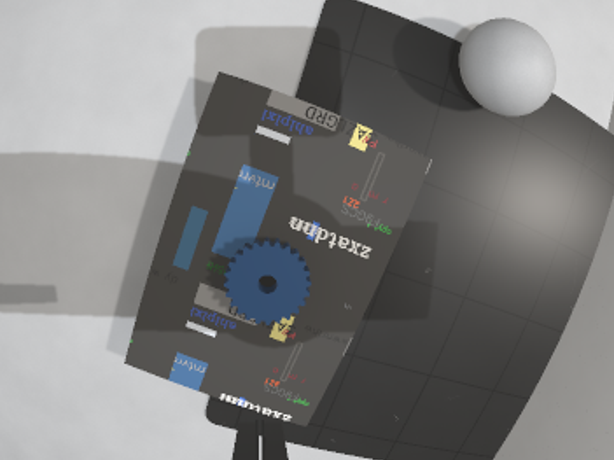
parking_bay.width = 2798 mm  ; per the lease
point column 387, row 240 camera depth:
225 mm
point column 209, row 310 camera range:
224 mm
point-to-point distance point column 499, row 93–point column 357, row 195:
95 mm
